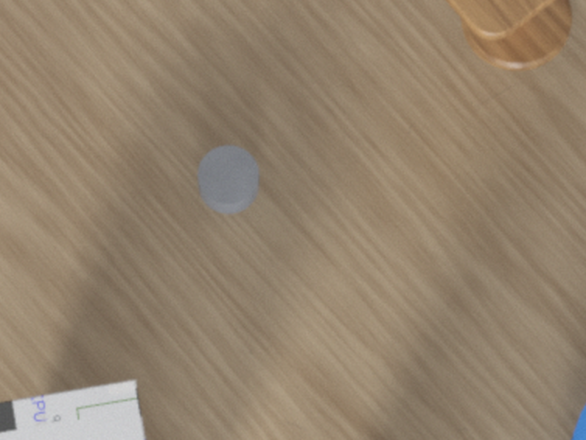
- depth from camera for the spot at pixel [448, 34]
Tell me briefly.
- About 5.6 ft.
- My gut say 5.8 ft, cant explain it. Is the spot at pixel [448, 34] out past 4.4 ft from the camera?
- yes
